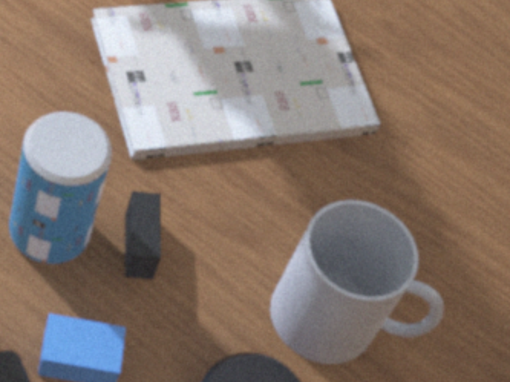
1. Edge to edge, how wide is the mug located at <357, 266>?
0.123 metres
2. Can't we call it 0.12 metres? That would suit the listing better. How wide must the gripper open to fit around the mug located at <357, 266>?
0.123 metres
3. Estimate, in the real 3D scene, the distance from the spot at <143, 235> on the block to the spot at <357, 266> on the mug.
0.179 metres
